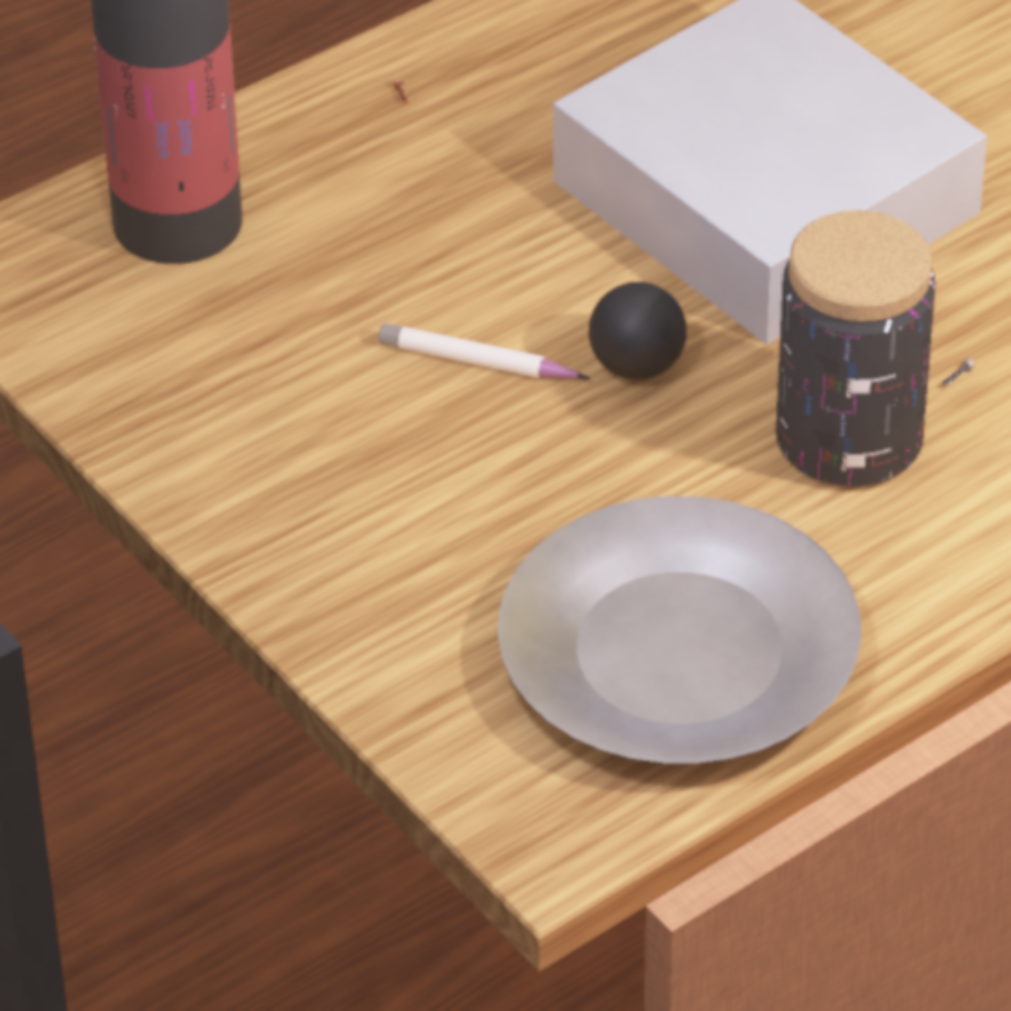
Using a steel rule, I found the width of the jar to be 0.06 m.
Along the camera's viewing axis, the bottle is 1.82 m out.
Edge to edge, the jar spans 0.06 m.
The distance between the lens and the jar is 1.77 m.
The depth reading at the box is 1.91 m.
